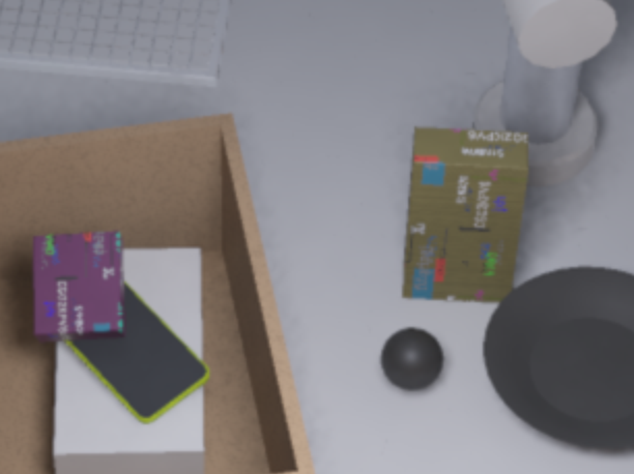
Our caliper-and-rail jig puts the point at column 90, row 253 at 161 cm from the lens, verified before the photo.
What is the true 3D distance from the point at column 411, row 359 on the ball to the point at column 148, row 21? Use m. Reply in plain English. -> I get 0.39 meters.
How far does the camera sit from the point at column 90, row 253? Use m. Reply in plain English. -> It's 1.61 meters away.
